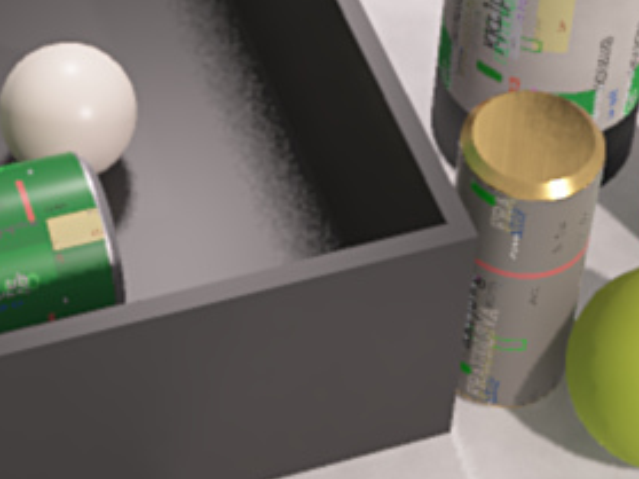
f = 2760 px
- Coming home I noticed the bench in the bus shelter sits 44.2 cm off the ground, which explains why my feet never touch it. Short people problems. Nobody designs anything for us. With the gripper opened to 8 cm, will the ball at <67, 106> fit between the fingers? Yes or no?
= Yes.
